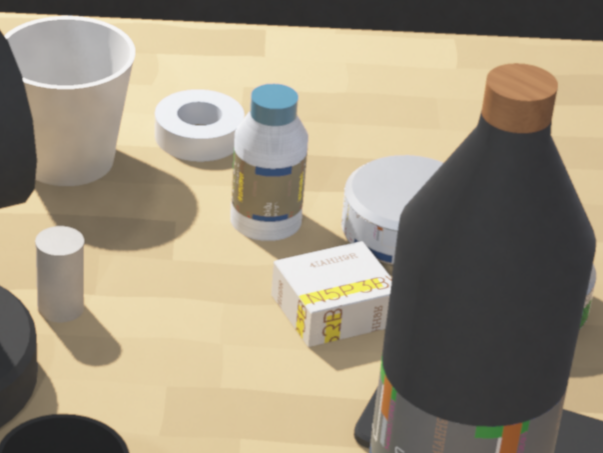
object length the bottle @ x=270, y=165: 0.1 m.
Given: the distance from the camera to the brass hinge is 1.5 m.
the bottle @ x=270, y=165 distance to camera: 1.2 m.
